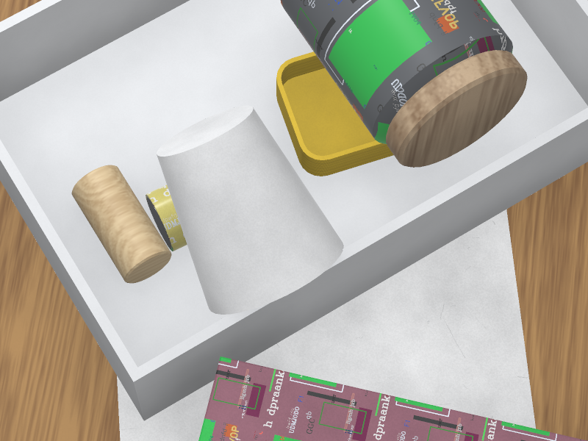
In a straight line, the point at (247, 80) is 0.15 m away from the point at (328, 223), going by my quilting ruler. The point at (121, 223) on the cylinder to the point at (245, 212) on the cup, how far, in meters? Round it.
Around 0.11 m

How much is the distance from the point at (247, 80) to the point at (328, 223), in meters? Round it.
0.15 m

